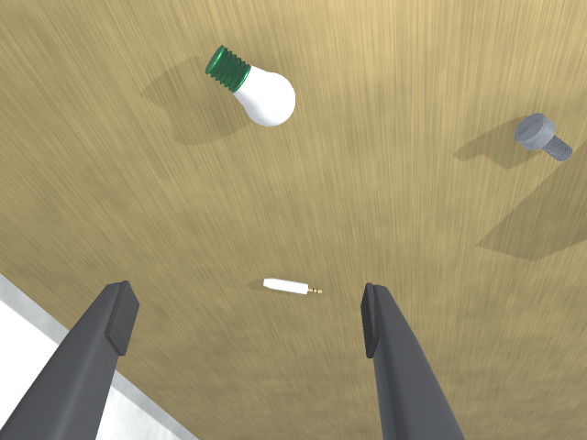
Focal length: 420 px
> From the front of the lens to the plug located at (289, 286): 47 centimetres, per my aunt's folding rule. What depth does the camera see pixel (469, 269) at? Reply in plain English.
Measured from the camera, pixel (469, 269) is 45.4 centimetres away.
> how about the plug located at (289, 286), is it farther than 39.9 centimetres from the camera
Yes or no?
Yes
